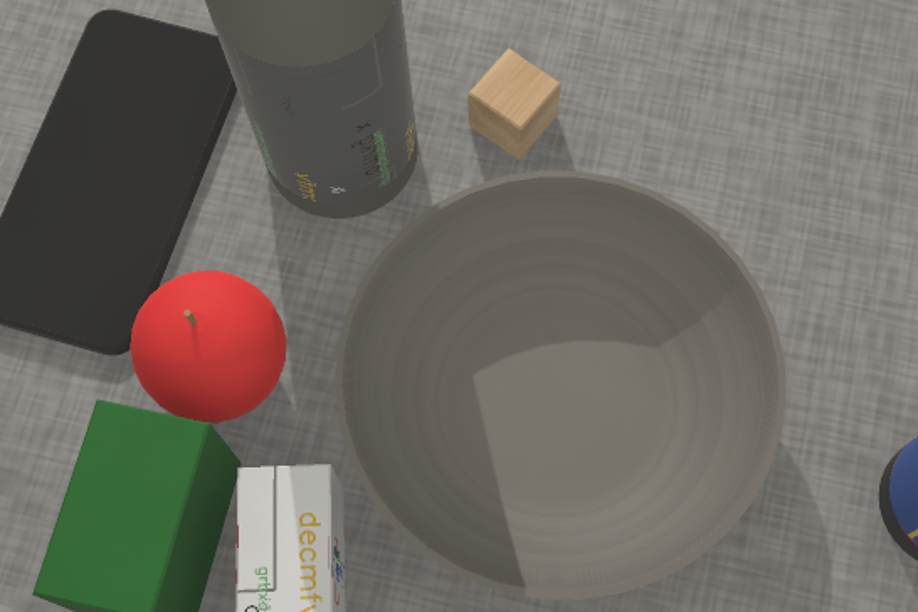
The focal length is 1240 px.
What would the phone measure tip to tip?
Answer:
Approx. 6.2 in
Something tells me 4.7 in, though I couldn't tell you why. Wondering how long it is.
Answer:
Approx. 6.2 in
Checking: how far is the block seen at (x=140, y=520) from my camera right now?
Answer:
Approx. 17.5 in
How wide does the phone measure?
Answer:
Approx. 3 in
